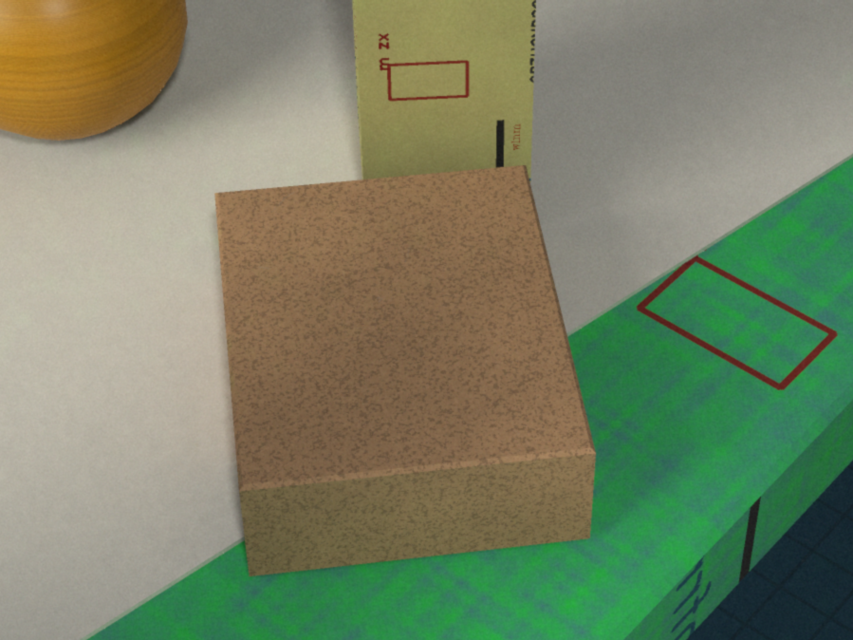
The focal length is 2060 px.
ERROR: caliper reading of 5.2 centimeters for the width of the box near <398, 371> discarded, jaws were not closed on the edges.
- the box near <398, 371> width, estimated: 6.6 centimeters.
